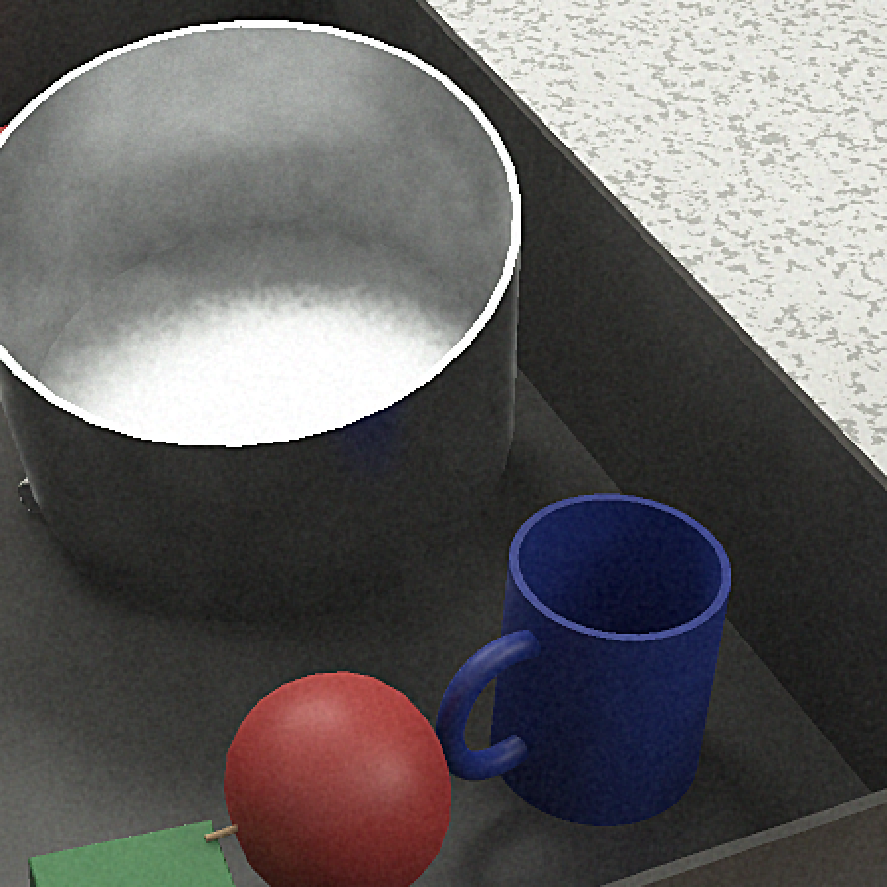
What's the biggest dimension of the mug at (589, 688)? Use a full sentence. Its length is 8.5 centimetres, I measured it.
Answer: The span of the mug at (589, 688) along its longest direction is 8.5 centimetres.
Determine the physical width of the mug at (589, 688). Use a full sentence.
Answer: The width of the mug at (589, 688) is 5.6 centimetres.
